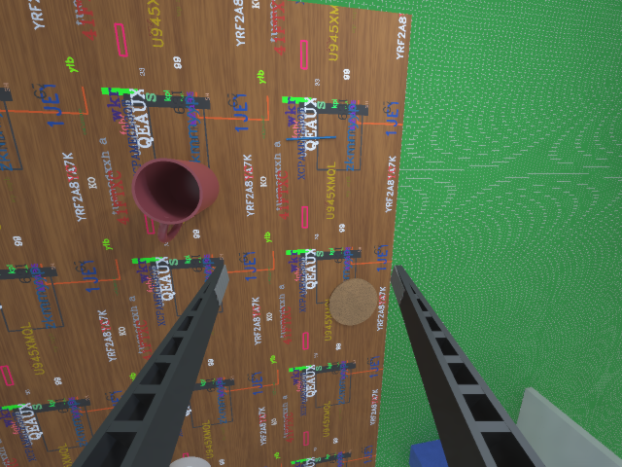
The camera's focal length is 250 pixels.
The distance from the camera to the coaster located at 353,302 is 18 inches.
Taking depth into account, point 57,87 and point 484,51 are 59 inches apart.
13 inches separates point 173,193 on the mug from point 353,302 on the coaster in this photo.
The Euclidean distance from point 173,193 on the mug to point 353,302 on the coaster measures 13 inches.
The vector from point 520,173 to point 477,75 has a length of 20 inches.
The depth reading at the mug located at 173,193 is 14 inches.
